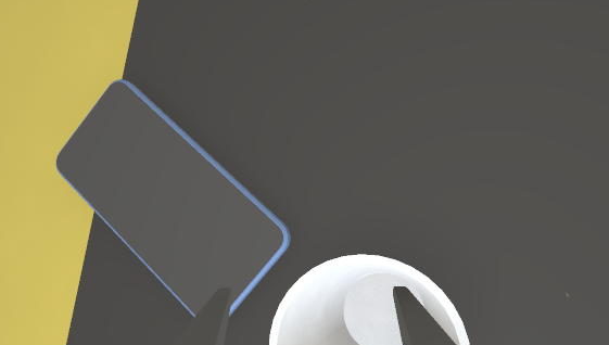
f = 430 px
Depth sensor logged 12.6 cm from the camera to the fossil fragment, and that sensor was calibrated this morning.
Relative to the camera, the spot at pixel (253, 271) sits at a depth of 23.6 cm.
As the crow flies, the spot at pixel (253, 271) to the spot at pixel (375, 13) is 16 cm.
